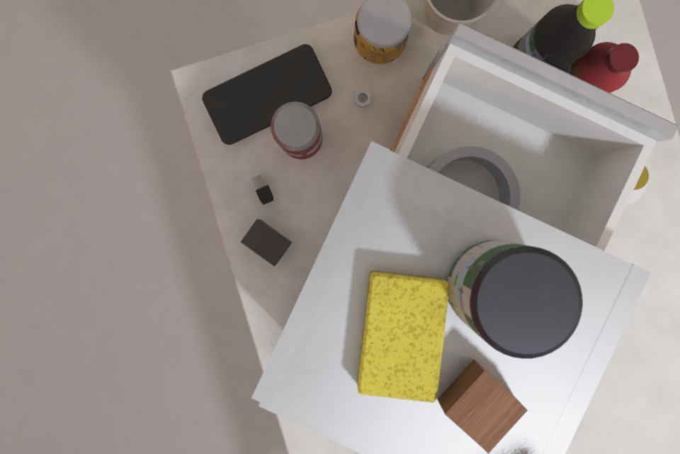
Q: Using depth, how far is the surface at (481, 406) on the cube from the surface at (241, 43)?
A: Estimated: 140.9 centimetres.
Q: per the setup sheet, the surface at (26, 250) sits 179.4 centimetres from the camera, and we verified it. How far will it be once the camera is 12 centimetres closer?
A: Going by the figure you gave, it's 167.4 centimetres.
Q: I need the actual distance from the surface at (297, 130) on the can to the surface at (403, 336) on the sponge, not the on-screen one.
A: 30.9 centimetres
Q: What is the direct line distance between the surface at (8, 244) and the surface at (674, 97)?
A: It comes to 166.1 centimetres.
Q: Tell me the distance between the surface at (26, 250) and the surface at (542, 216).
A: It comes to 143.1 centimetres.
